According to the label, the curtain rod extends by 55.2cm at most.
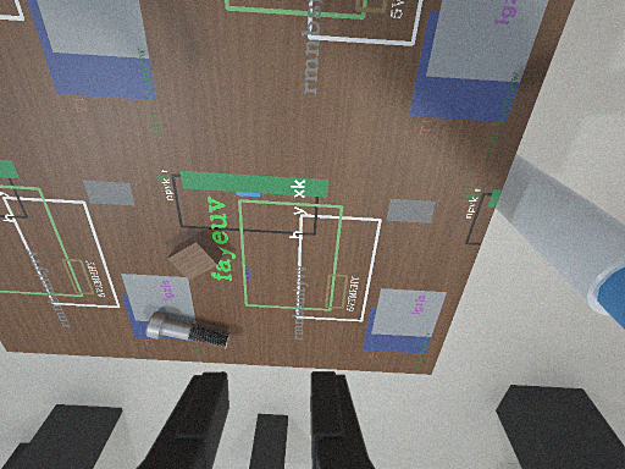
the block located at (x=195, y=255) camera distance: 34.7cm
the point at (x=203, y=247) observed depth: 34.4cm
